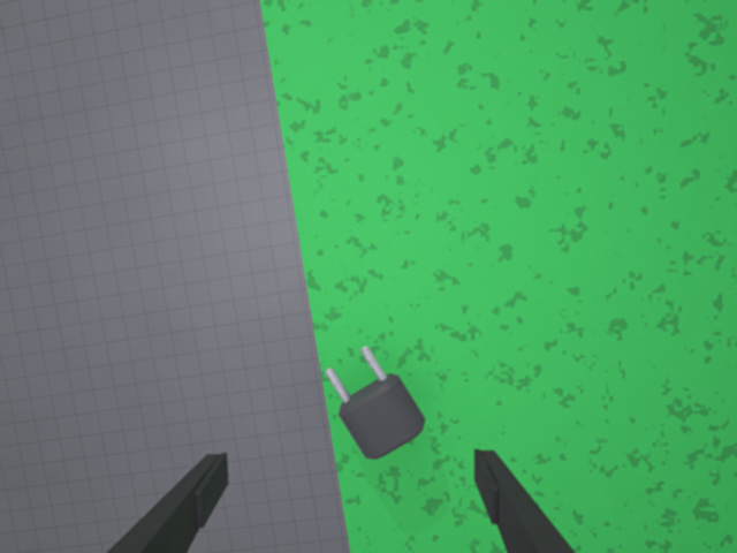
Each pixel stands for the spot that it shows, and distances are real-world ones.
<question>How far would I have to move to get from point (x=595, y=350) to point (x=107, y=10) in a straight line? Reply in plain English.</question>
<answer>Roughly 0.276 m.</answer>
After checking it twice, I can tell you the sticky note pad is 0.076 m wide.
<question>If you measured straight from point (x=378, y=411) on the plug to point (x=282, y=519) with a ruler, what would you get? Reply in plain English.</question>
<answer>Approximately 0.081 m.</answer>
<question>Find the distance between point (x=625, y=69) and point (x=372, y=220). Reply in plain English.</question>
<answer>Around 0.129 m.</answer>
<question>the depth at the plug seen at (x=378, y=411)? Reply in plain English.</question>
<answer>About 0.192 m from the camera.</answer>
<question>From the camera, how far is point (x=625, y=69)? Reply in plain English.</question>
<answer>Its depth is about 0.197 m.</answer>
